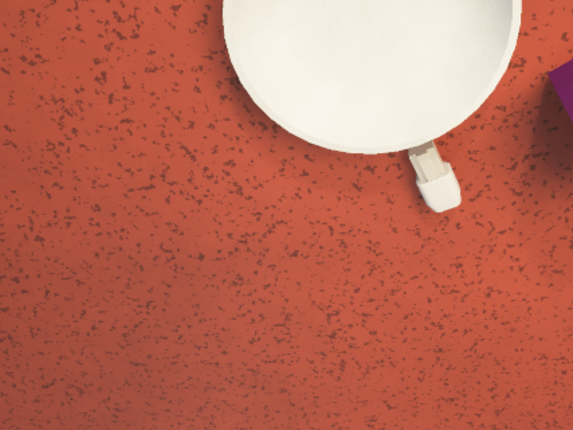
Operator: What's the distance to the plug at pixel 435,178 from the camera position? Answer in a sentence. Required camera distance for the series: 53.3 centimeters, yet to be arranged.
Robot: It's roughly 28.2 centimeters from the lens.
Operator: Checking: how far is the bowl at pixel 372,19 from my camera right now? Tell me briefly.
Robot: 24.6 centimeters or so.
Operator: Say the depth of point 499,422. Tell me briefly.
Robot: Roughly 41.6 centimeters.
